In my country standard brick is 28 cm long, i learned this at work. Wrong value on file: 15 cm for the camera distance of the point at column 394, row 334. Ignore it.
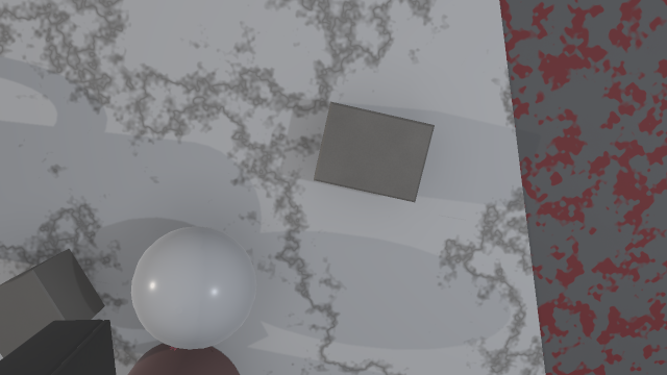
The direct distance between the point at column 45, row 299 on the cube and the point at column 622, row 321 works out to 34 cm.
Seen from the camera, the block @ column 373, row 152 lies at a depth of 29 cm.
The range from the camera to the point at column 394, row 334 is 33 cm.
